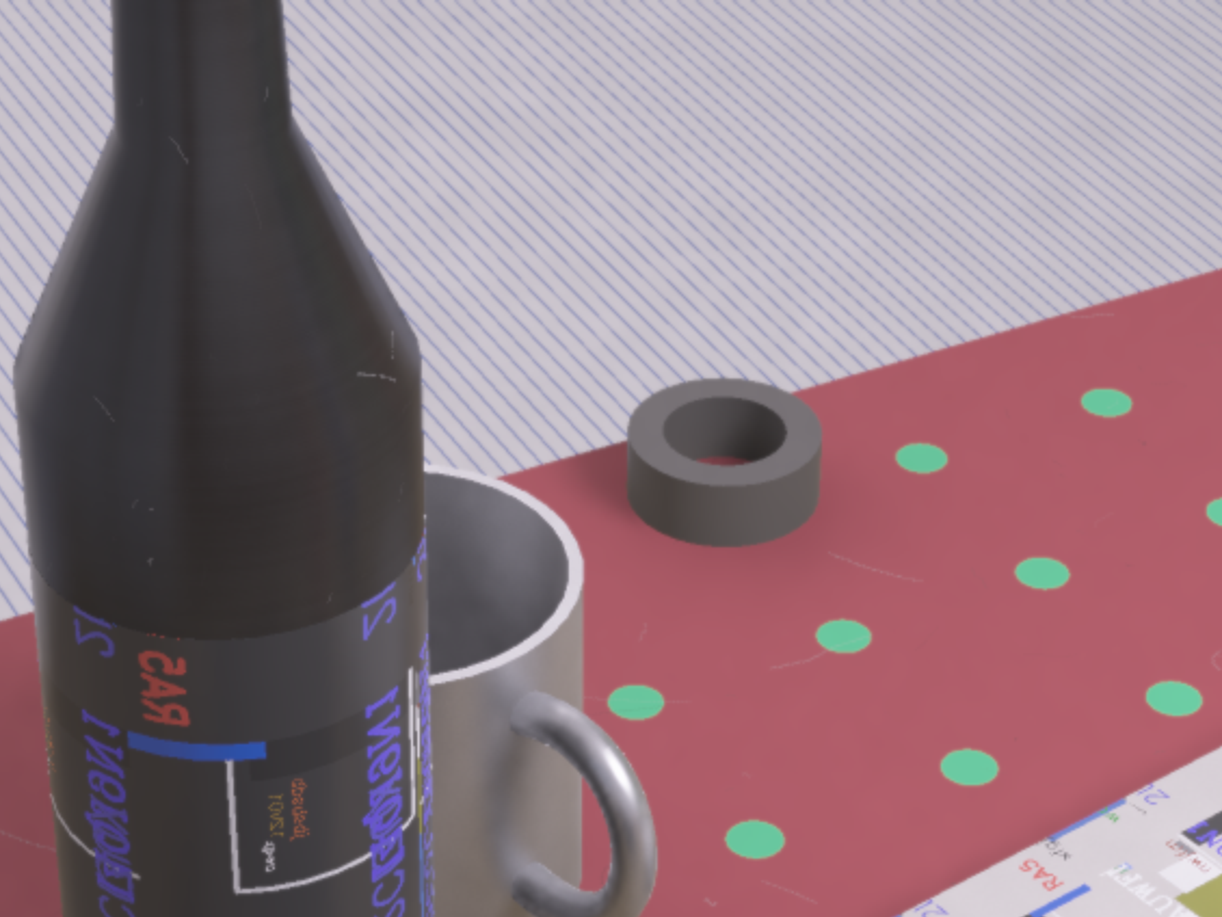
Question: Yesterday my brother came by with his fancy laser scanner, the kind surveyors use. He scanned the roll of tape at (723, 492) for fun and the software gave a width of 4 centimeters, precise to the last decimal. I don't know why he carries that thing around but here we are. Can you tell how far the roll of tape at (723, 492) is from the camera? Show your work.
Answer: Physical size ~ 4.0 cm (your figure)
Edge pixels: (628, 462), (820, 462)
Size in the image = 820 - 628 = 192 px
Focal length ~ 3960 px
Distance from the camera = focal length * physical size / size in the image = 3960 * 4.0 / 192 = 82.5 cm
